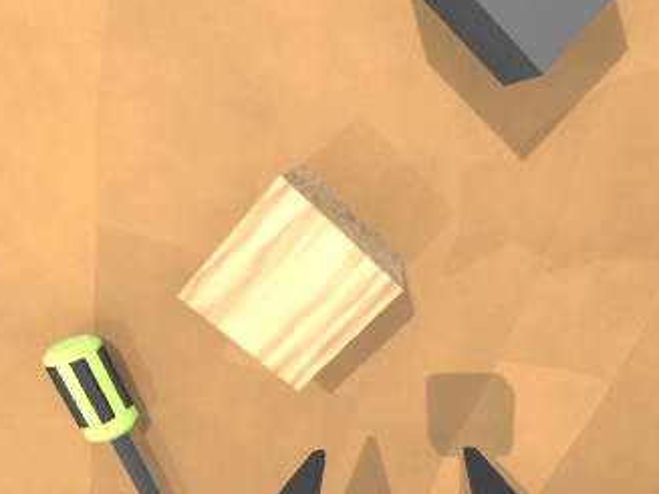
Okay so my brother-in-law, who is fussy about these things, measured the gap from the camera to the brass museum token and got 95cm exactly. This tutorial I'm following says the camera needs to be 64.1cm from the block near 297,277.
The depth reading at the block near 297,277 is 15.5cm.
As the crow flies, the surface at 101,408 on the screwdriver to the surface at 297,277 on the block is 11.2cm.
